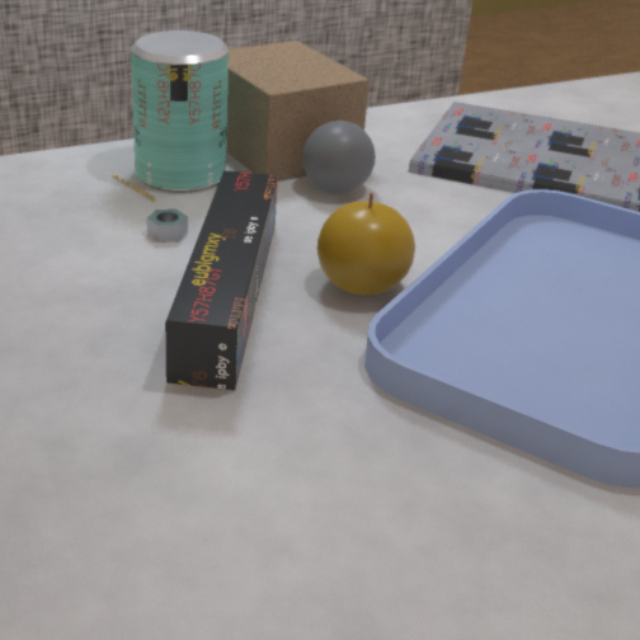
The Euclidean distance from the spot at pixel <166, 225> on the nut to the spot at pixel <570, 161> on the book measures 14 inches.
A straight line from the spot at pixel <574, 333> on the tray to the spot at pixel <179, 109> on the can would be 12.7 inches long.
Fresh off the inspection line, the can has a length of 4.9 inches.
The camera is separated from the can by 28.5 inches.
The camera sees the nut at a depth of 27 inches.
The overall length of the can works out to 4.9 inches.
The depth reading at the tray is 23.5 inches.
